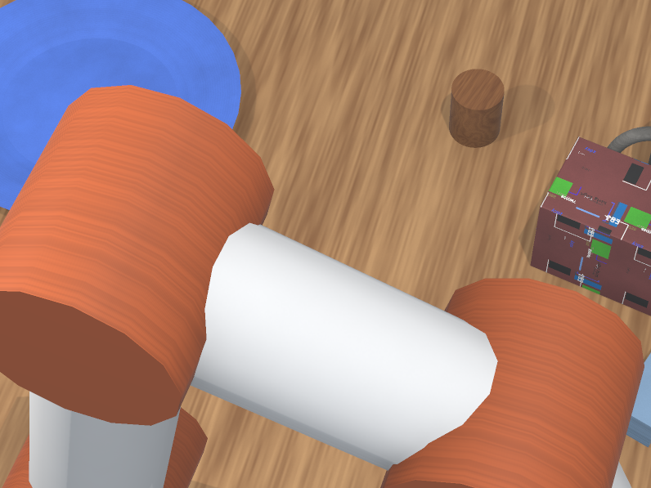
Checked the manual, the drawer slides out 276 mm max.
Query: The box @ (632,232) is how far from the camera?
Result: The depth is 998 mm.
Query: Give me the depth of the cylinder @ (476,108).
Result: It's 1095 mm away.
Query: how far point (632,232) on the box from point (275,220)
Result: roughly 258 mm
